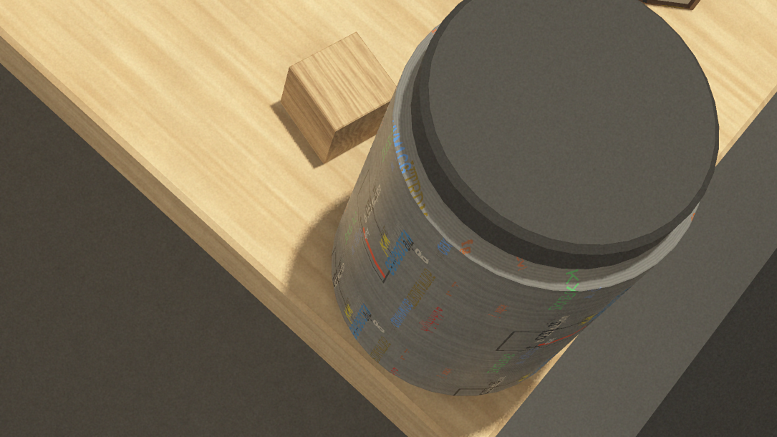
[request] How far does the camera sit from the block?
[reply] 44.8cm
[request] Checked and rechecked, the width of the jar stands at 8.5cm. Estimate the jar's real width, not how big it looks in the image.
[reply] 8.5cm
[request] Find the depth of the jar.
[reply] 32.4cm
